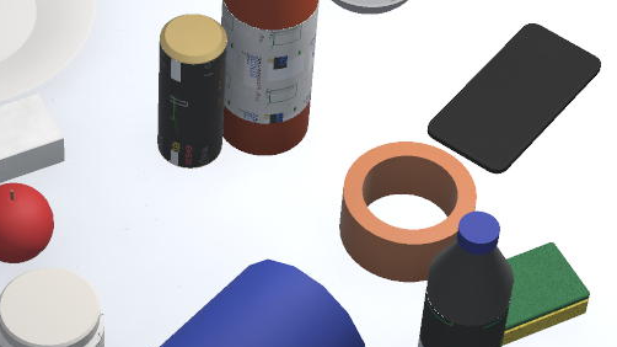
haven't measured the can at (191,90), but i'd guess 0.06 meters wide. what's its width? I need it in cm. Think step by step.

Distance ≈ 218.4 cm
Endpoints: (158, 89), (223, 92)
Size in pixels = √((223 - 158)² + (92 - 89)²) = 65 px
Focal length ≈ 2750 px
Physical size = distance × size in pixels / focal length = 218.4 × 65 / 2750 = 5.2 cm
